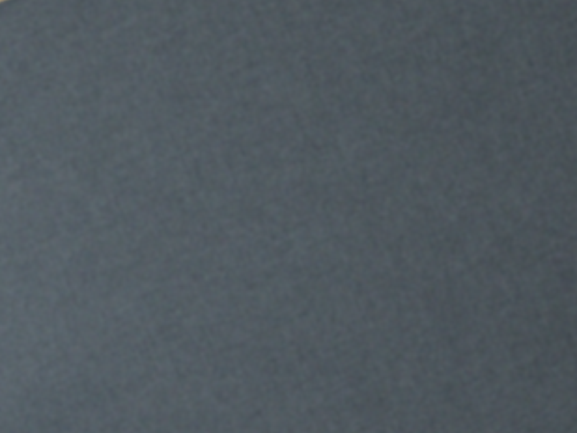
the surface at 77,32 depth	206mm
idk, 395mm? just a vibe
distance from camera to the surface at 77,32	206mm
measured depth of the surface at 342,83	217mm
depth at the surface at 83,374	206mm
